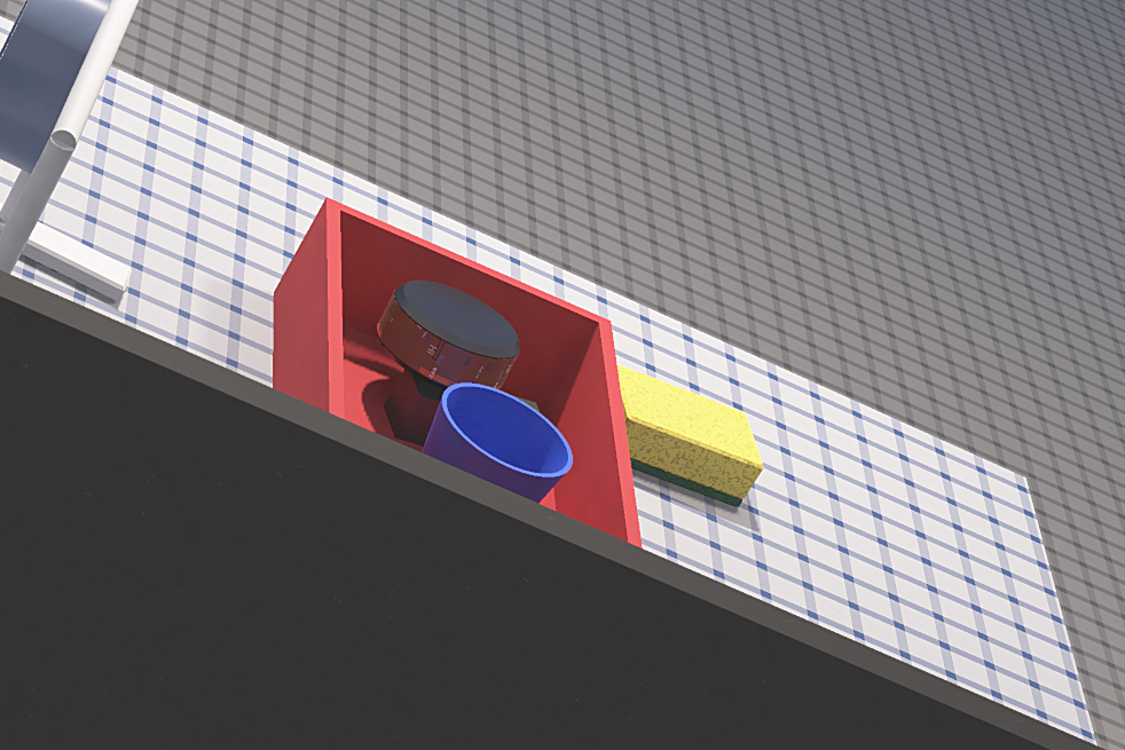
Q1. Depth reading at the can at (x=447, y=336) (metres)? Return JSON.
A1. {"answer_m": 2.37}

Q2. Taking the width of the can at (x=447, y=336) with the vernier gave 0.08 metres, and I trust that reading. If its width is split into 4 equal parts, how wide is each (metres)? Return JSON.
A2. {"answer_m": 0.02}

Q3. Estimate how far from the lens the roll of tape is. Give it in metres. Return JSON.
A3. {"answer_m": 2.08}

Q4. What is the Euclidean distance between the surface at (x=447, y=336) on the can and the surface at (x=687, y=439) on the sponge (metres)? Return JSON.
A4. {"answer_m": 0.2}

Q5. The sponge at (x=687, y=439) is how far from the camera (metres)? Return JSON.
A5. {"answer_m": 2.39}

